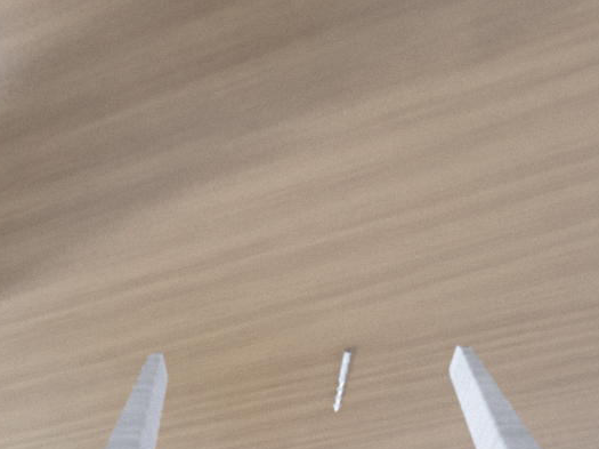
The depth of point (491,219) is 0.207 meters.
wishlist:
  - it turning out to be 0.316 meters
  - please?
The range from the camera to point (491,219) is 0.207 meters.
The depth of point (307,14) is 0.148 meters.
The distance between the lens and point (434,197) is 0.197 meters.
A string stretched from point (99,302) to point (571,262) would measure 0.22 meters.
